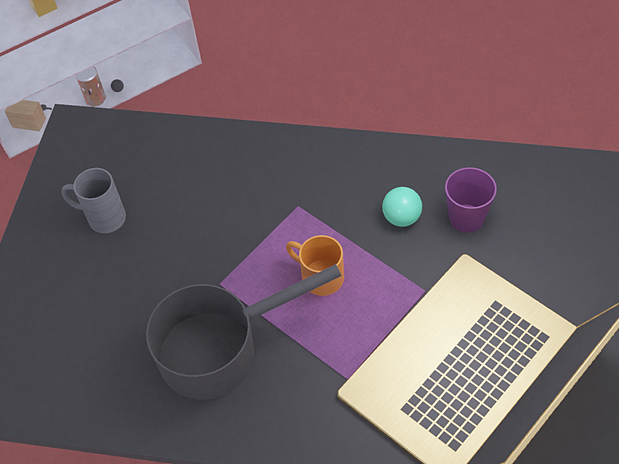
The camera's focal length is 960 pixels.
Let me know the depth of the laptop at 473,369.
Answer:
~159 centimetres
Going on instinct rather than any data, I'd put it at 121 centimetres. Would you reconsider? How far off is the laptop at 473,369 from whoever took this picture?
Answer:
~159 centimetres
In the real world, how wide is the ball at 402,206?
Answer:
~7 centimetres
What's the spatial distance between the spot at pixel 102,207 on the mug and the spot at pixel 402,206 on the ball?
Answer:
~54 centimetres
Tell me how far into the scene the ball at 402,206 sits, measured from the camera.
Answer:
~171 centimetres
